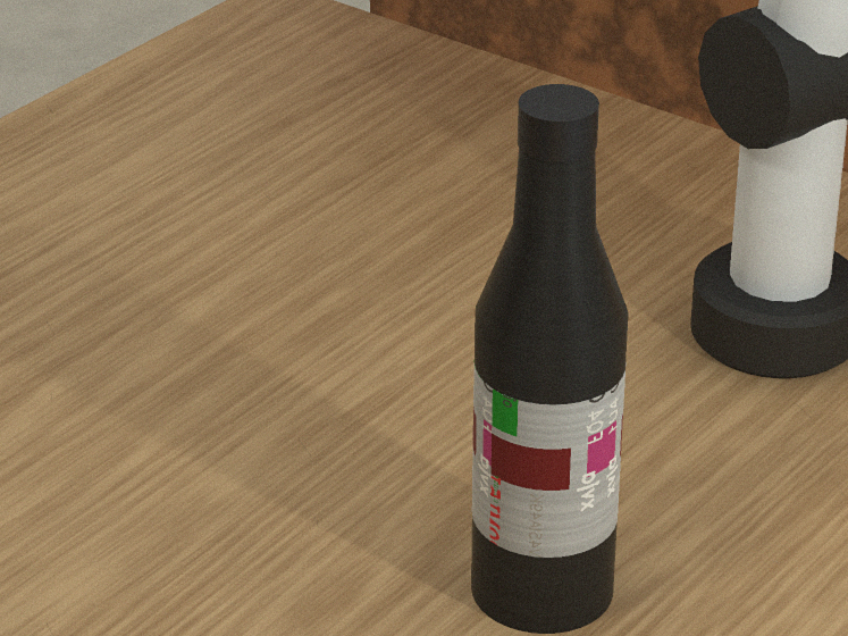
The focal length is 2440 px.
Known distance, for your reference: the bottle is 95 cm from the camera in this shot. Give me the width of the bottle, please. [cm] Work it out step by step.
Depth = 95.0 cm (from the question)
Endpoints: (475, 357), (625, 360)
Size in the image = sqrt((625 - 475)^2 + (360 - 357)^2) = 150 px
Physical size = depth * size in the image / focal length = 95.0 * 150 / 2440 = 5.8 cm
